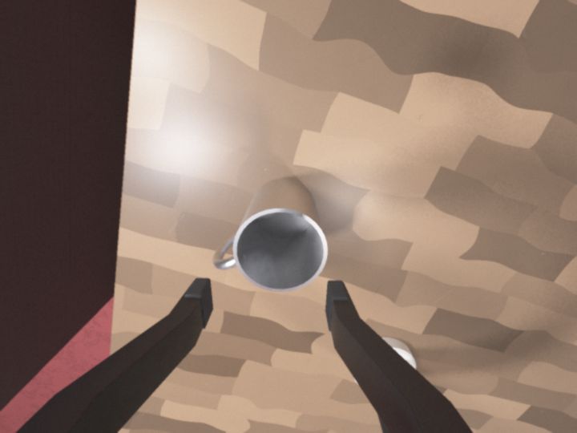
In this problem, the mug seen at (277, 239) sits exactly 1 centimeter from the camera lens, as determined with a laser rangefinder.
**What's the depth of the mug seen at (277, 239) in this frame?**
I think there's been a mix-up: it looks like 30.5 centimeters, not 1 centimeter.

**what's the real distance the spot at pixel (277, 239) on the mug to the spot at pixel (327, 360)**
21.7 centimeters

